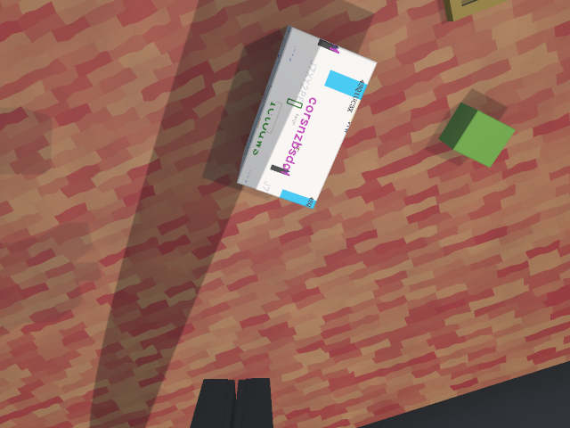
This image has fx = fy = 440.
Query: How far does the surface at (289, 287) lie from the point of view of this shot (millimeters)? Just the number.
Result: 428
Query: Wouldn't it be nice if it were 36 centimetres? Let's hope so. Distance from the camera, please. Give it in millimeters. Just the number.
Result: 428
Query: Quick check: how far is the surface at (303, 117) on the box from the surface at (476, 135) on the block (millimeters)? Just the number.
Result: 143
